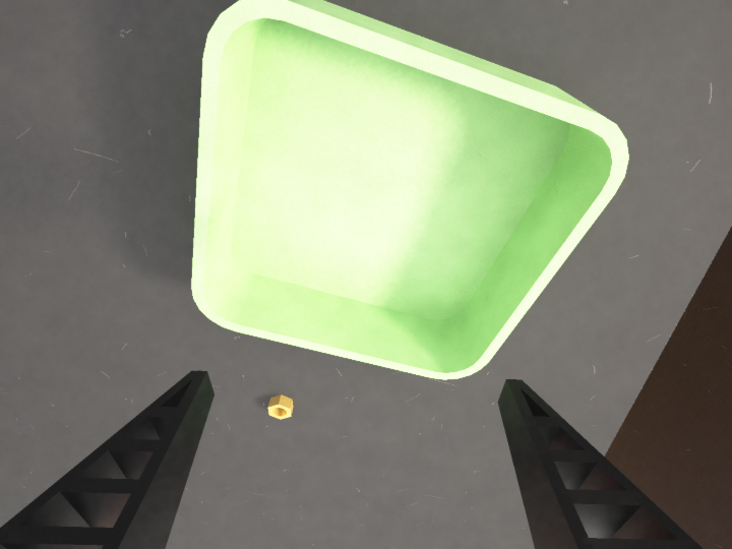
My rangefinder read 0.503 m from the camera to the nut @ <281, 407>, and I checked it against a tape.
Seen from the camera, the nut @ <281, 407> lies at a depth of 0.503 m.
